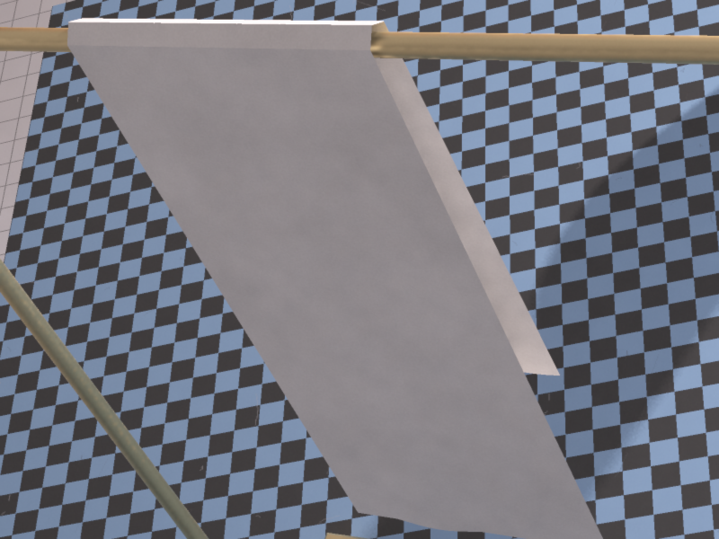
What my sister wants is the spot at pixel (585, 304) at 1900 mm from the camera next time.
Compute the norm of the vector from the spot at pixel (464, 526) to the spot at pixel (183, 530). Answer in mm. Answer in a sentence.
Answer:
It's about 172 mm.
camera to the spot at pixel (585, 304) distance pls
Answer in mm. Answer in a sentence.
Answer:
The camera is 1198 mm from the spot at pixel (585, 304).
